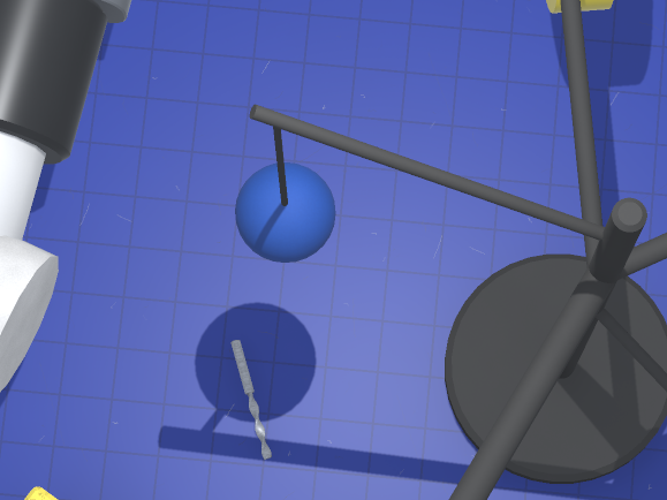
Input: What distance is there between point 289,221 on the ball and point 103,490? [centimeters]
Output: 24.2 centimetres
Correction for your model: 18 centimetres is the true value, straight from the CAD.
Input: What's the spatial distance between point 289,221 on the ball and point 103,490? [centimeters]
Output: 18 centimetres
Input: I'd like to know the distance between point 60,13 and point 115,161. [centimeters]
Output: 9.7 centimetres
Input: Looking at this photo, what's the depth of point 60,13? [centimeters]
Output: 81.5 centimetres
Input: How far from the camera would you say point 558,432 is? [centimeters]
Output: 86.8 centimetres
